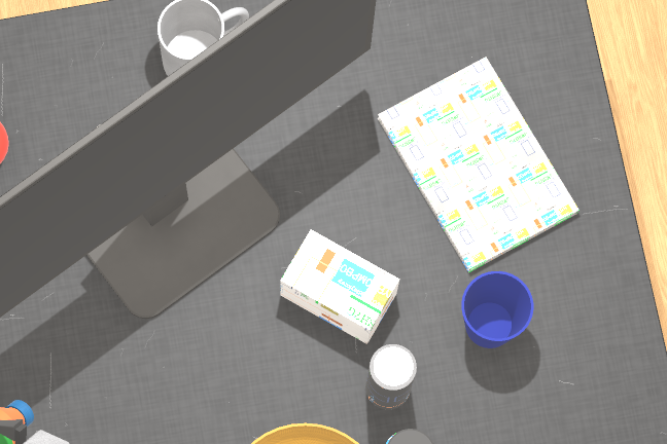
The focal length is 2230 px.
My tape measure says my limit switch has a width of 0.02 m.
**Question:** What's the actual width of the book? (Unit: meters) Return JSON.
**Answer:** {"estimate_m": 0.15}

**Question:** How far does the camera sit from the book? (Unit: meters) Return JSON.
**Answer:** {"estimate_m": 2.68}

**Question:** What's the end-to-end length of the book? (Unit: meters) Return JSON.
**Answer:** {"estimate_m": 0.22}

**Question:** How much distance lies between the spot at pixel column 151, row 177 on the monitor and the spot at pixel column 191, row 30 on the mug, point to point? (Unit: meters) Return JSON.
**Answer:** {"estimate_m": 0.34}

